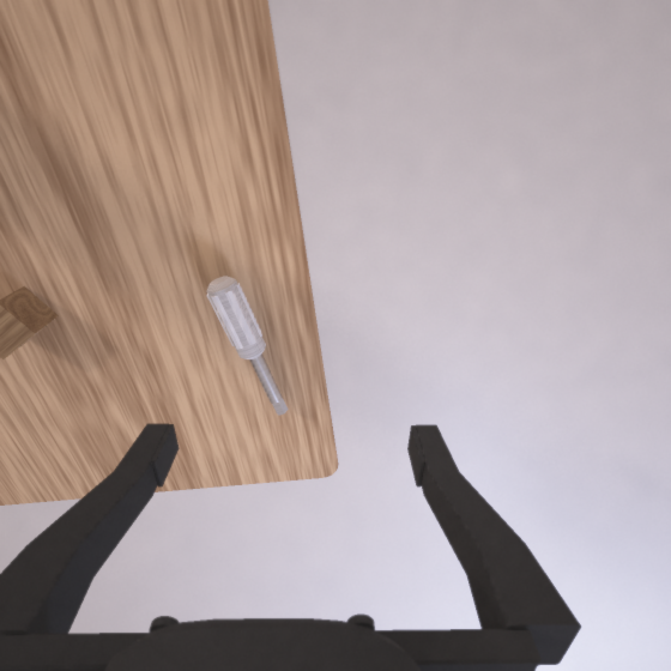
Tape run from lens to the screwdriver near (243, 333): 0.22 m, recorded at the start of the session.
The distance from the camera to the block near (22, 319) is 0.21 m.
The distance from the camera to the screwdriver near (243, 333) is 0.22 m.
